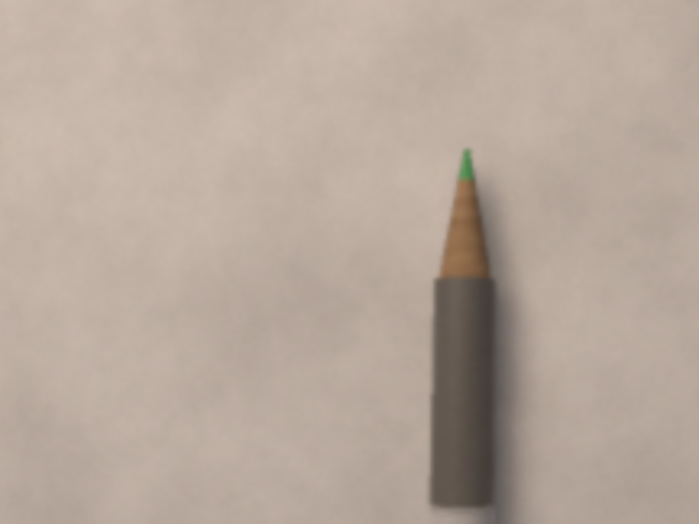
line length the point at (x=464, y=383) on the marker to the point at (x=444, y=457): 2 cm
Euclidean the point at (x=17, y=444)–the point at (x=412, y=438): 12 cm
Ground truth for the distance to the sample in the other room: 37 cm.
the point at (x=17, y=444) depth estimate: 30 cm
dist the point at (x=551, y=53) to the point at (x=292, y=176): 8 cm
